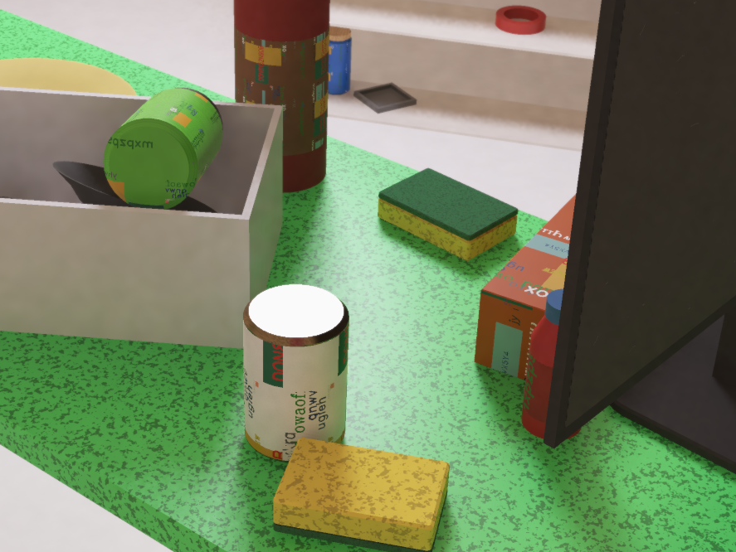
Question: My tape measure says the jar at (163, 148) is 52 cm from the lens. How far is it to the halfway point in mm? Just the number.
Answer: 260

